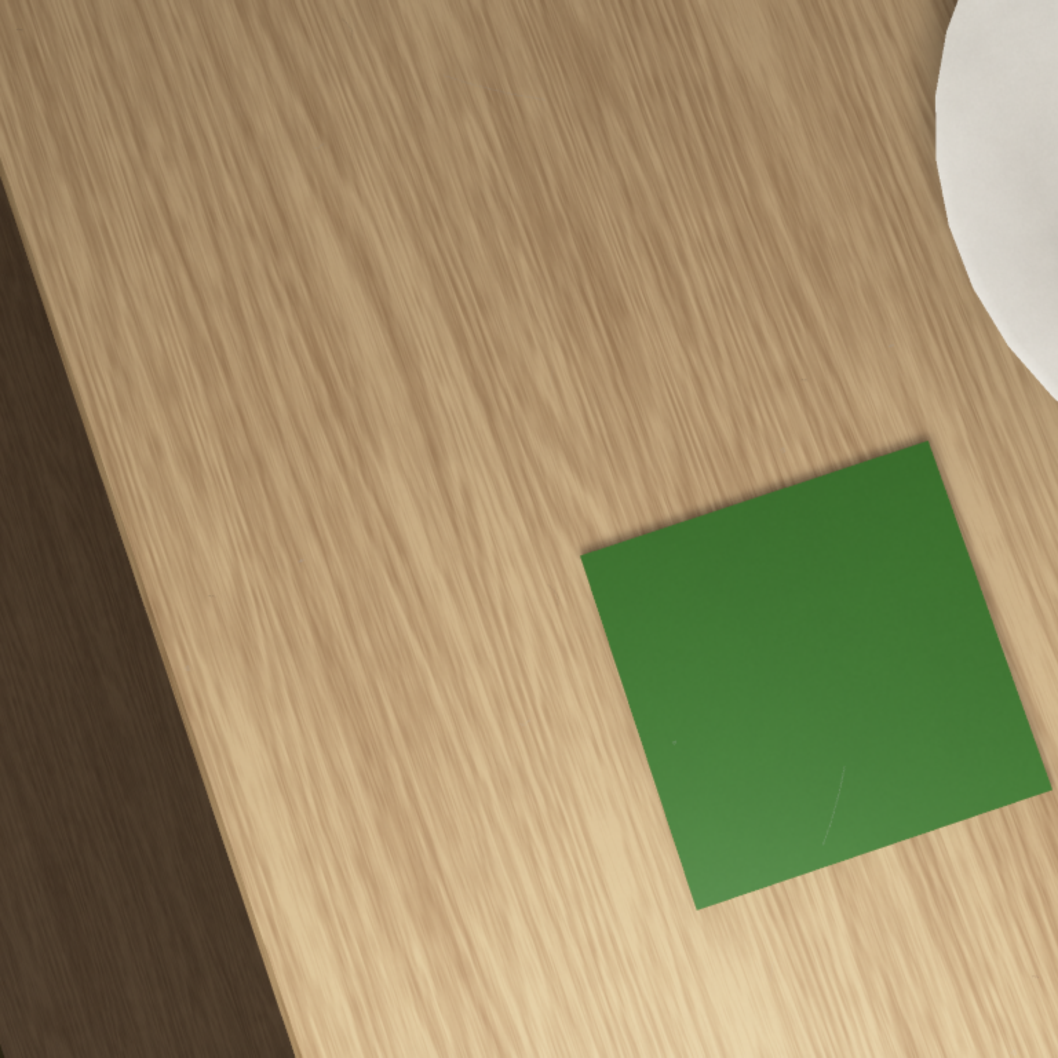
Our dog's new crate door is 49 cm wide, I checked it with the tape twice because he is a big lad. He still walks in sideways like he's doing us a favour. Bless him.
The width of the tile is 9 cm.
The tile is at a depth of 58 cm.
